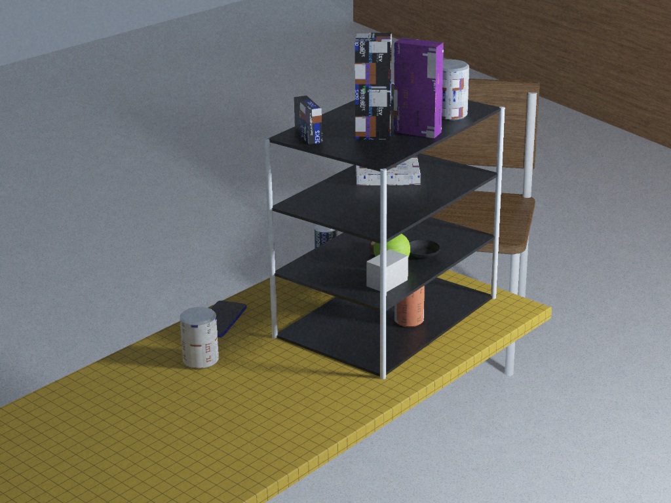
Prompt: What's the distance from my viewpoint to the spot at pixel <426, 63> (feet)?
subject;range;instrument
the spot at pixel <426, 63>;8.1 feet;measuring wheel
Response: 8.1

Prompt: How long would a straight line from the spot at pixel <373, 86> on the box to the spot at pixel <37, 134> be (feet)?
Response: 13.1

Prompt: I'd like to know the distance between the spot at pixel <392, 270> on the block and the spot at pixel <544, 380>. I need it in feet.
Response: 5.3

